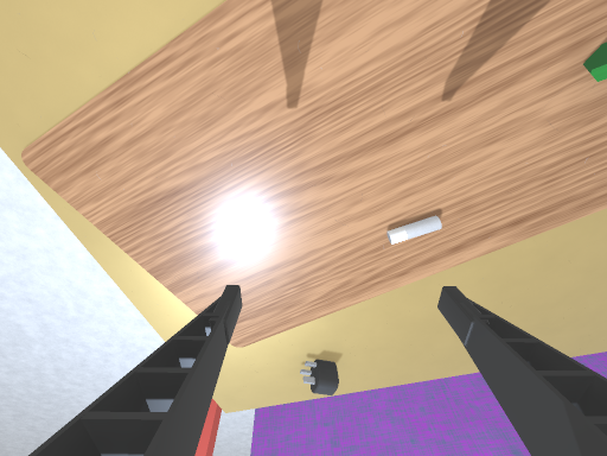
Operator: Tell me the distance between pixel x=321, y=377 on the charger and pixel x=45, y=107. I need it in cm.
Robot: 40.6 cm
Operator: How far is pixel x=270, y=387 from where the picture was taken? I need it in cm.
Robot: 41.1 cm
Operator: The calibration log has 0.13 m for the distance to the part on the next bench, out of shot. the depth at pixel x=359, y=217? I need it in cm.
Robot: 24.6 cm
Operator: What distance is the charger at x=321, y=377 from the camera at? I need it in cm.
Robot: 34.4 cm
